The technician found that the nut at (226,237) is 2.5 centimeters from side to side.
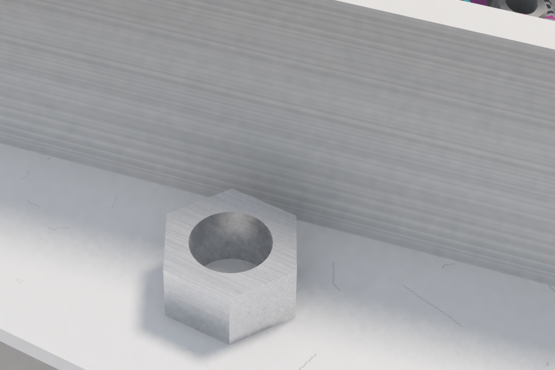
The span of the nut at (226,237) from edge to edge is 2.5 centimeters.
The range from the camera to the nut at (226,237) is 35.2 centimeters.
